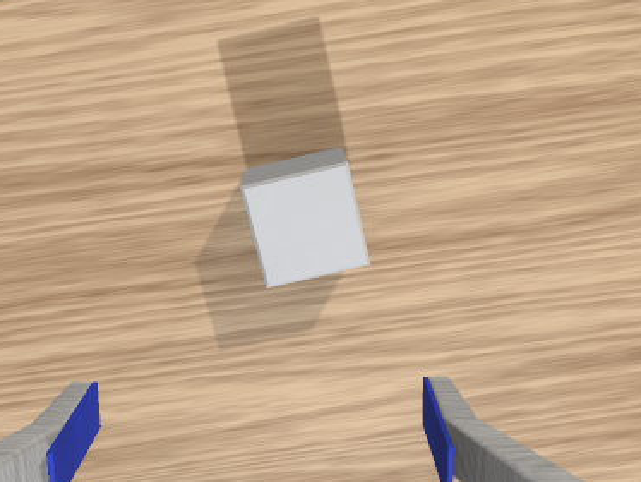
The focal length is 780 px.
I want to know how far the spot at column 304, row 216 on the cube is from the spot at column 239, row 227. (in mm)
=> 46 mm
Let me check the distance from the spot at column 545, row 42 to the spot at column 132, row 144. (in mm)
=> 157 mm
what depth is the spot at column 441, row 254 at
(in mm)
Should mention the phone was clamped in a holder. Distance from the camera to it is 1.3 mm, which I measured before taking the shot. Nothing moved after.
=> About 304 mm, going by the photo. Is 1.3 mm a typo?
